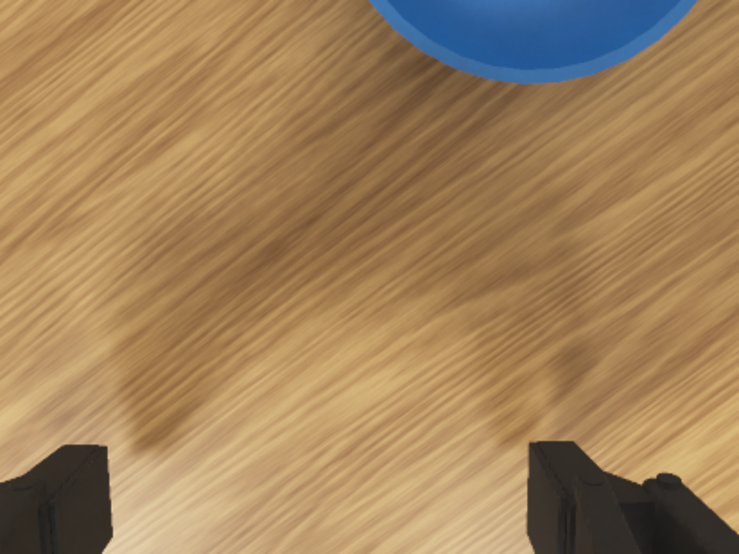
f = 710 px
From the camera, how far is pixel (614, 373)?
18.5 cm
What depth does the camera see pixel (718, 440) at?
18.7 cm
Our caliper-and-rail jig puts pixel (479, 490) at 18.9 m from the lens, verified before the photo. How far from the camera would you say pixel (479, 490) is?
That 18.9 m doesn't fit this picture. I'd estimate 18.9 cm.
